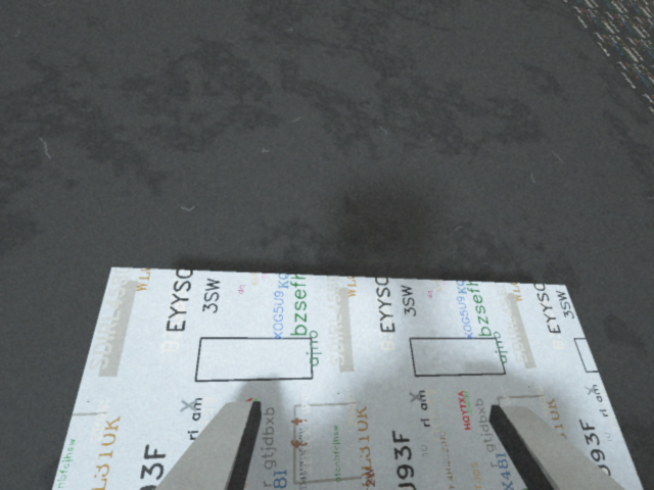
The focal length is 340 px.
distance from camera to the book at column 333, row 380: 10.7 cm
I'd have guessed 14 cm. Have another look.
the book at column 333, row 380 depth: 10.7 cm
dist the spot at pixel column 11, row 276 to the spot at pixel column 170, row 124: 9.7 cm
